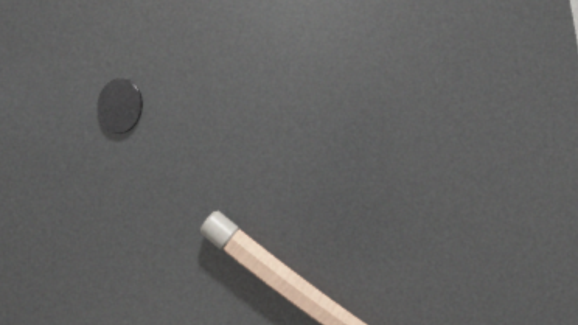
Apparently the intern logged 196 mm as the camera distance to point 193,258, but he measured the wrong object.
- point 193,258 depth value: 158 mm
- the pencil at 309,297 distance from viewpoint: 141 mm
